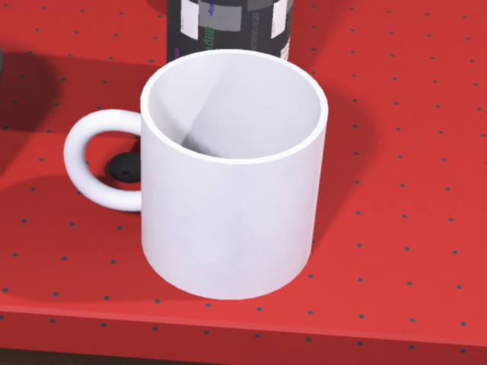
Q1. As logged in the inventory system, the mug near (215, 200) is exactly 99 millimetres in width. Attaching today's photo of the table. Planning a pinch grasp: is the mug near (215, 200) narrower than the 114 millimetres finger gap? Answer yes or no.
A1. yes

